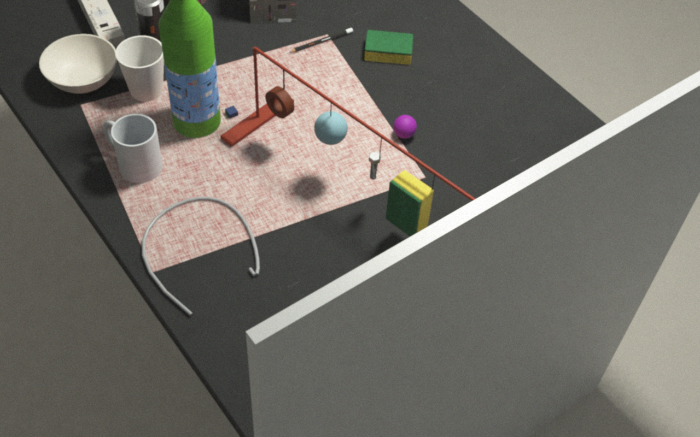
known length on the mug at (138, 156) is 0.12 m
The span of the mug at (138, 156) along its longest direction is 0.12 m.
